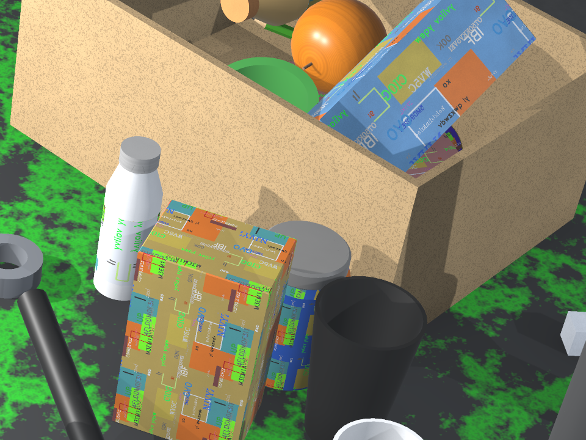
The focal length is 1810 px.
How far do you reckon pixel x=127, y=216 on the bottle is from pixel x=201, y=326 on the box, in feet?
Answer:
Approx. 0.5 ft.
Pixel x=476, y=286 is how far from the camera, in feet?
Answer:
Approx. 4.9 ft.
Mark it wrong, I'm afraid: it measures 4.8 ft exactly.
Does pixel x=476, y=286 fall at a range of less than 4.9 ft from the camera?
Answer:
Yes.
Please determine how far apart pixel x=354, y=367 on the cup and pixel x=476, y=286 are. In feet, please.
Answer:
Approx. 0.9 ft.
